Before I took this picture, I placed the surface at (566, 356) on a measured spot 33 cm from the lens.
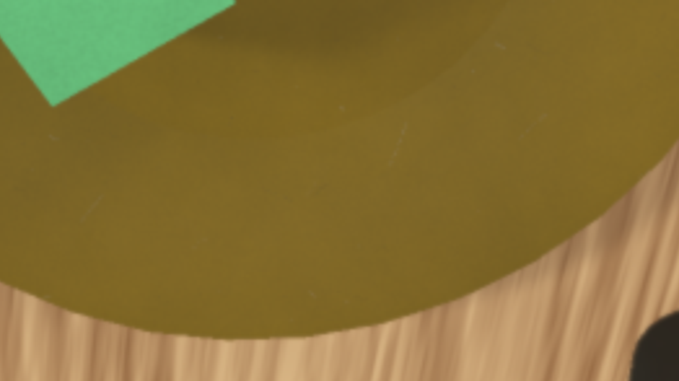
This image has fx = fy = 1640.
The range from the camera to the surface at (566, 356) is 33 cm.
